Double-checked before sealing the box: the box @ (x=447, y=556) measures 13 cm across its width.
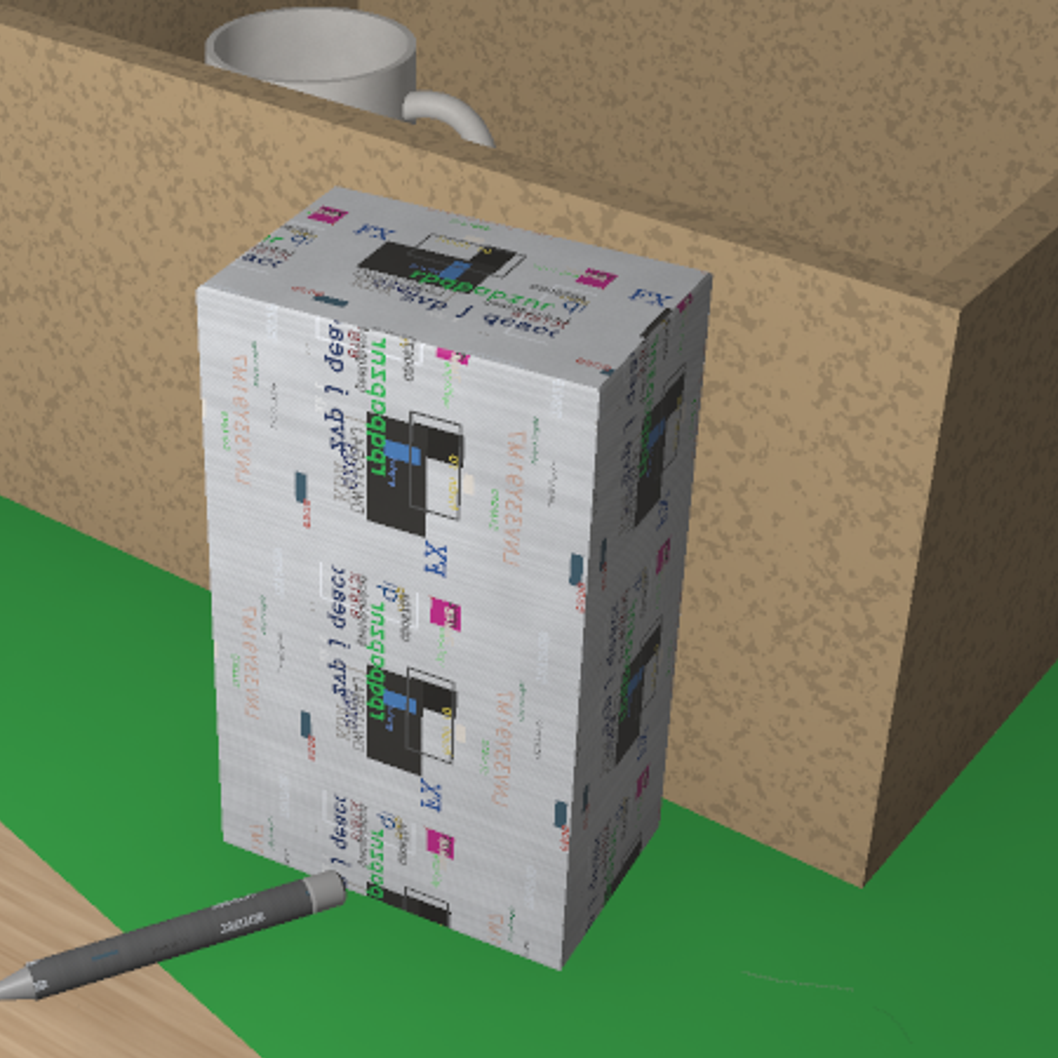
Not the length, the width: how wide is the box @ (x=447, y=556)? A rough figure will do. 13 cm
